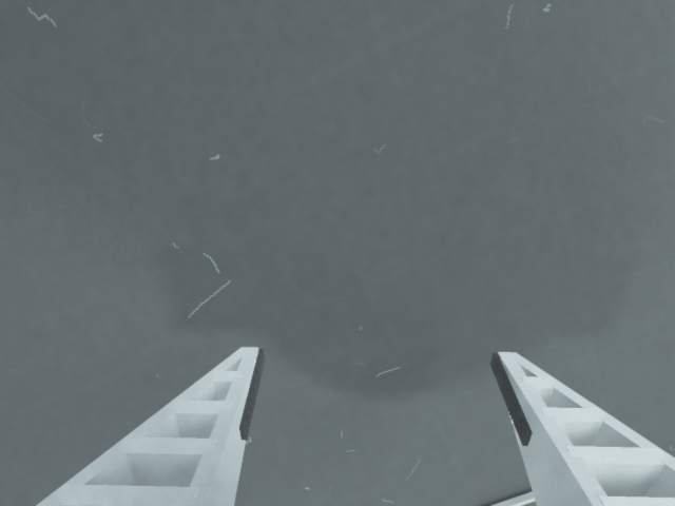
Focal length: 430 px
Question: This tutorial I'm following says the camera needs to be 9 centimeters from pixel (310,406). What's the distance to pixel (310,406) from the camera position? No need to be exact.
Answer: 16 centimeters

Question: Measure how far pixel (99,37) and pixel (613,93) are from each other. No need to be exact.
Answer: 12 centimeters

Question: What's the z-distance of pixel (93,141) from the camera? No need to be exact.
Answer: 11 centimeters

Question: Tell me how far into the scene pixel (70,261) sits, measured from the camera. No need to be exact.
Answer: 12 centimeters

